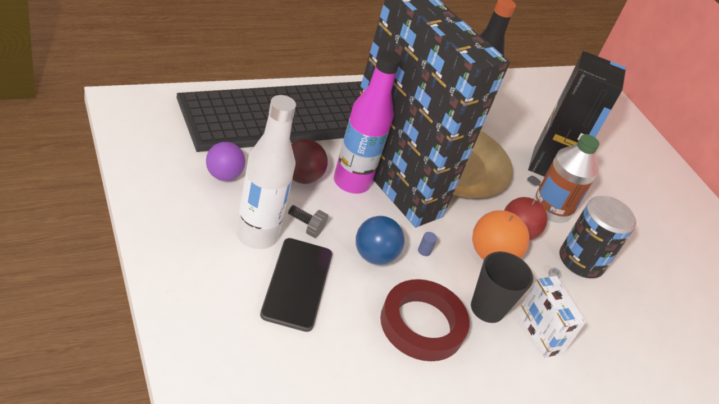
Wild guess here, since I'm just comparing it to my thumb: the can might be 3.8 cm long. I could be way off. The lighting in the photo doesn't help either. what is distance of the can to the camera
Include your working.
Actual span ≈ 12.6 cm
Endpoints: (572, 273), (620, 201)
Span in pixels = sqrt((620 - 572)^2 + (273 - 201)^2) = 87 px
Focal length ≈ 780 px
Distance from the camera = focal length * actual span / span in pixels = 780 * 12.6 / 87 = 113.0 cm
